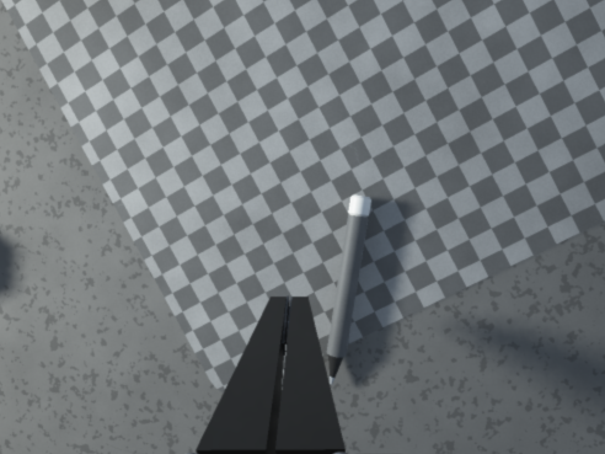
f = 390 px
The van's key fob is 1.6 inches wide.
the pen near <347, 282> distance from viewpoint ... 7.1 inches
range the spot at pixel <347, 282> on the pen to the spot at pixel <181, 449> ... 5.2 inches
